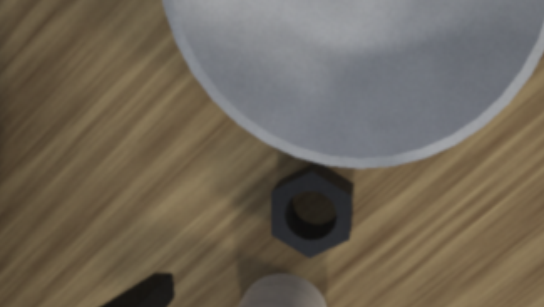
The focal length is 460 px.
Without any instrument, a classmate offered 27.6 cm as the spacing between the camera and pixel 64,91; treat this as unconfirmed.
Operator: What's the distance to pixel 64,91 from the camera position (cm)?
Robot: approximately 17.2 cm
